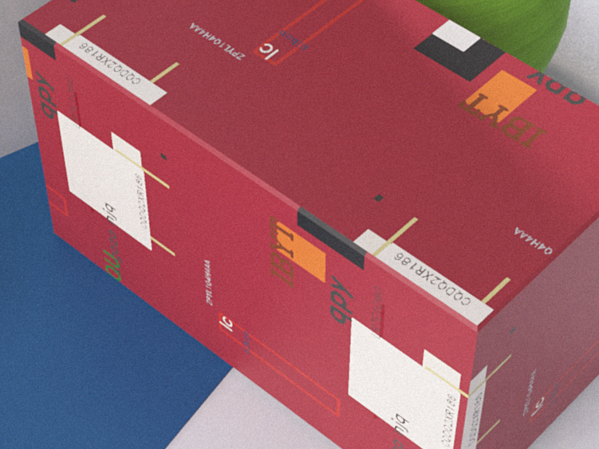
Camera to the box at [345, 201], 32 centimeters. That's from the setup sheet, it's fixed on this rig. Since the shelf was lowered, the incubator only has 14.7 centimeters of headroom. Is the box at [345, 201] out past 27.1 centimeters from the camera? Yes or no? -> Yes
